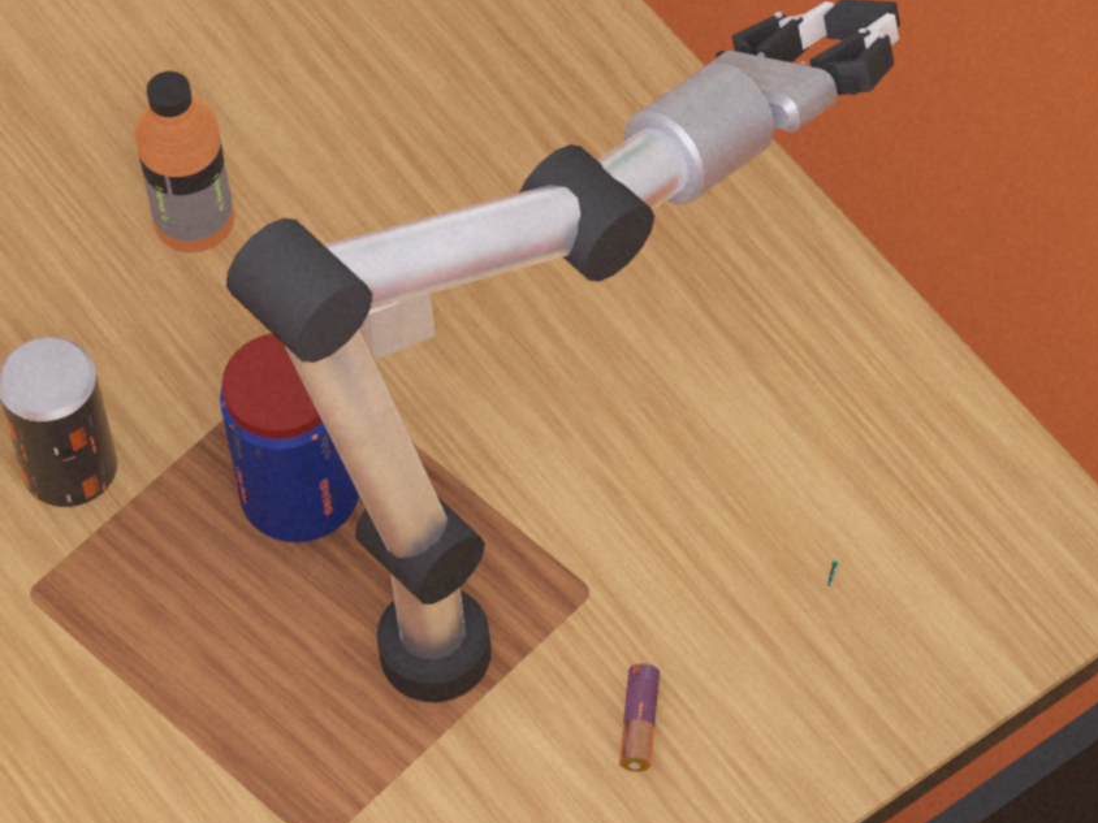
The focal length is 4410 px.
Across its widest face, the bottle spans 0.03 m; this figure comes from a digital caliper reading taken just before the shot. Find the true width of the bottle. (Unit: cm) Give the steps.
Actual span = 3.0 cm (from the question)
There's nothing to calculate: the width is 3.0 cm.
